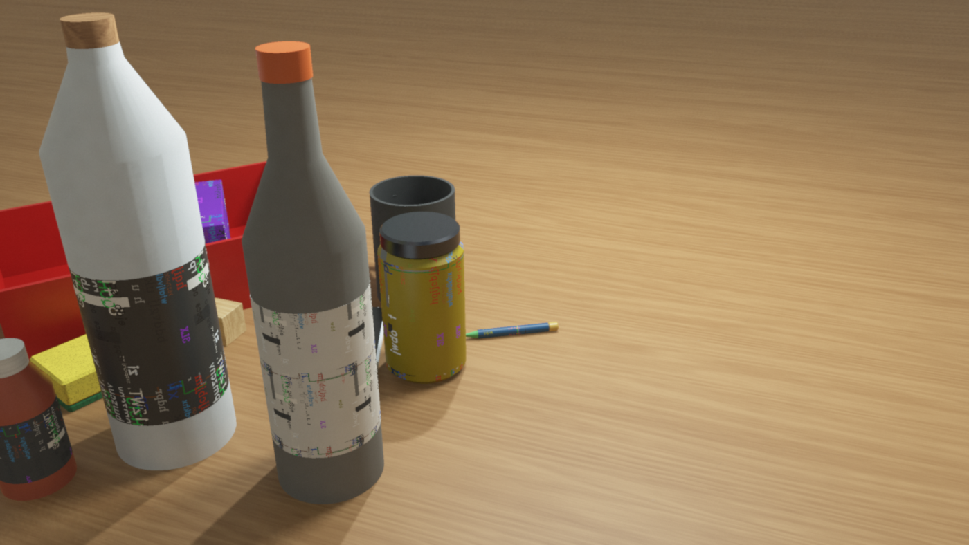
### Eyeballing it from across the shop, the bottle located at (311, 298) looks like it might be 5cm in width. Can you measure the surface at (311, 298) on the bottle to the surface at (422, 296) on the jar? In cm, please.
16.4cm

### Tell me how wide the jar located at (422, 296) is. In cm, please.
6.7cm

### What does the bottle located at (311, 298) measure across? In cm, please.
7.3cm

